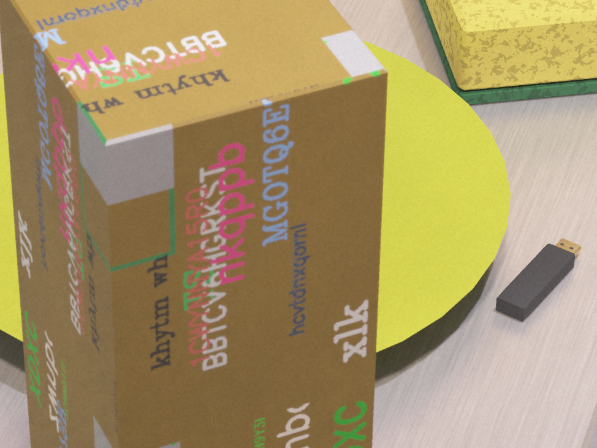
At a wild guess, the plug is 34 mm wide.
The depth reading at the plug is 882 mm.
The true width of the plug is 12 mm.
